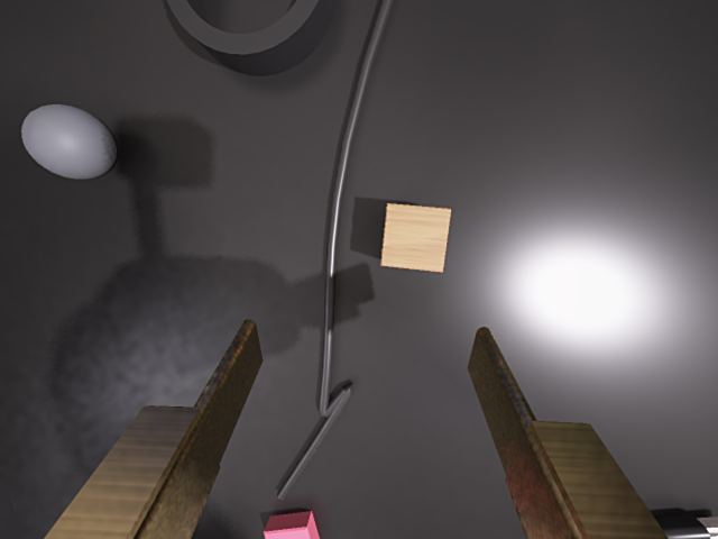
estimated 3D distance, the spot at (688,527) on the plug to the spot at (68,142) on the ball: 432 mm
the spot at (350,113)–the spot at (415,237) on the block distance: 87 mm
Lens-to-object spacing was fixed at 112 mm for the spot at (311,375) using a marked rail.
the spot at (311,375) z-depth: 112 mm
